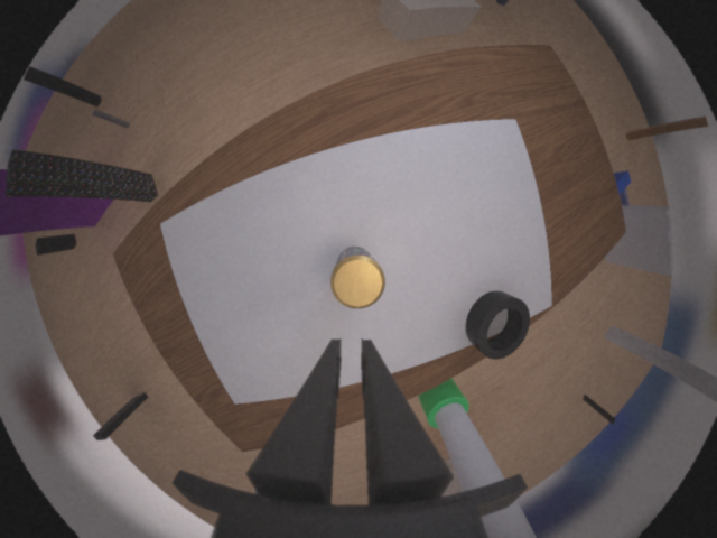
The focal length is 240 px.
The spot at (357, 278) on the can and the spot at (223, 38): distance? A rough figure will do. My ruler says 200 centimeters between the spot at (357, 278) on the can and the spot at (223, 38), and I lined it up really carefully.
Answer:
200 centimeters
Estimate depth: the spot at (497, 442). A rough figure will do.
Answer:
about 154 centimeters
